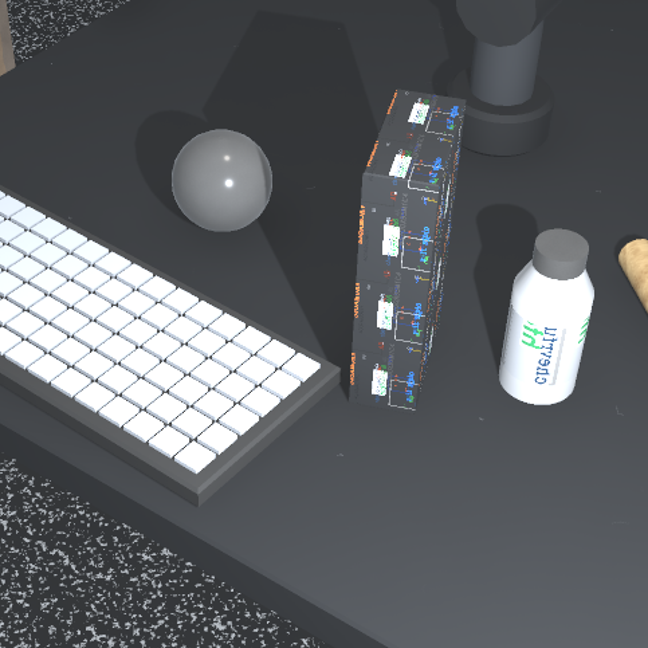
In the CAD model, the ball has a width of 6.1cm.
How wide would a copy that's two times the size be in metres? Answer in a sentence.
Going by the figure you gave, it's 0.122 m.

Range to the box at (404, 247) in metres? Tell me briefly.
0.689 m from the camera.

